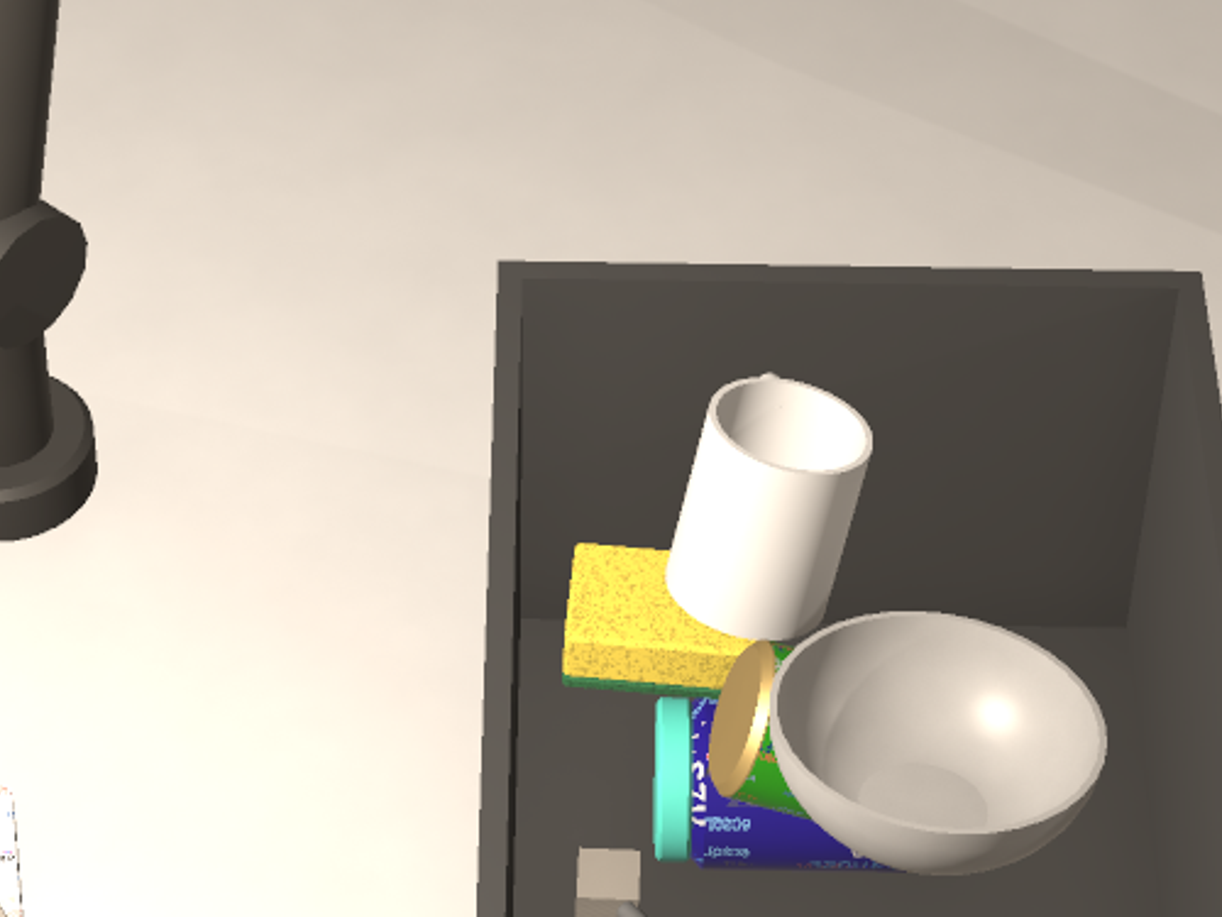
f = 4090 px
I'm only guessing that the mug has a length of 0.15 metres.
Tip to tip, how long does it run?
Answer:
0.11 metres
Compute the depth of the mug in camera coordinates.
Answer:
1.65 metres
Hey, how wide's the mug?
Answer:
0.07 metres
